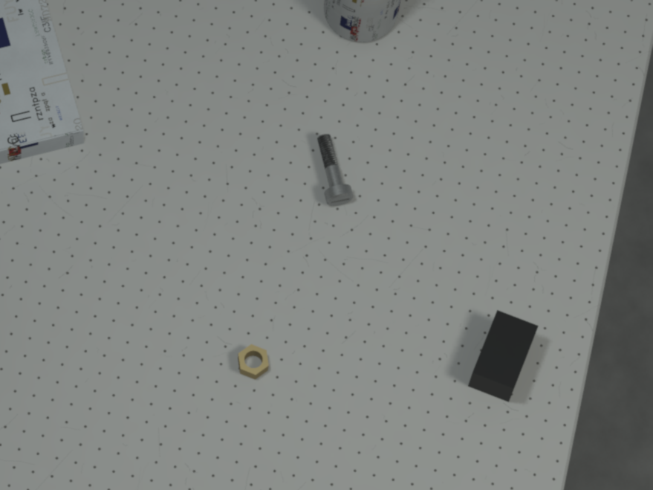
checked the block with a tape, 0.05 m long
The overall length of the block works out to 0.05 m.
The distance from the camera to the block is 1.72 m.
